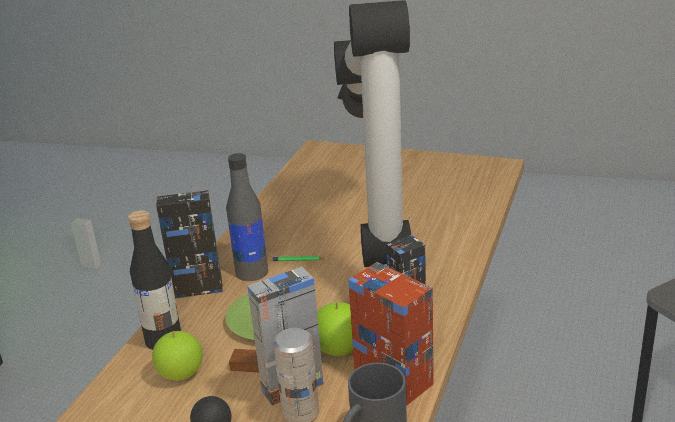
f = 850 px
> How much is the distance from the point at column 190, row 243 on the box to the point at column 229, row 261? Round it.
16 centimeters
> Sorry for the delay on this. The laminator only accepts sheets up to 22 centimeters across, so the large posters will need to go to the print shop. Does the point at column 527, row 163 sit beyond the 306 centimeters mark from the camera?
yes
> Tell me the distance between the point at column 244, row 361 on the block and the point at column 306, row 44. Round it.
264 centimeters
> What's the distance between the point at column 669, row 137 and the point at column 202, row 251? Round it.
266 centimeters
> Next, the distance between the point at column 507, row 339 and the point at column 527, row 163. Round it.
122 centimeters
